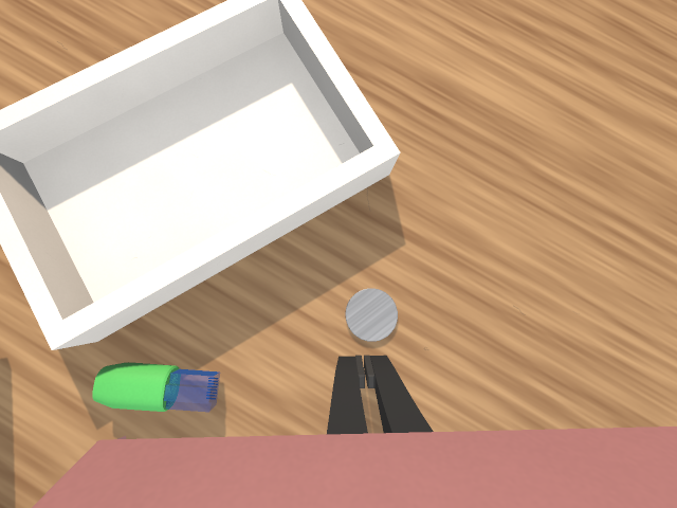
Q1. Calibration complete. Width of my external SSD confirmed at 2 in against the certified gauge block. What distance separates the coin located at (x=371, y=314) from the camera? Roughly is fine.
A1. Approx. 5 in

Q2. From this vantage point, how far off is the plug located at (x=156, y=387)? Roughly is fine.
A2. Approx. 4 in

